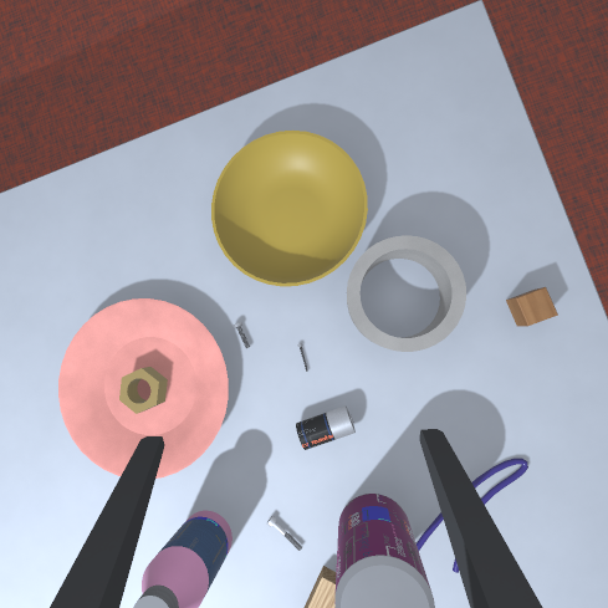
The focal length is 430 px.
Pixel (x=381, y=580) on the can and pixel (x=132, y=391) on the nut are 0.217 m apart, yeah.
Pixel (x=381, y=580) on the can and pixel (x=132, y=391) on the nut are 0.217 m apart.
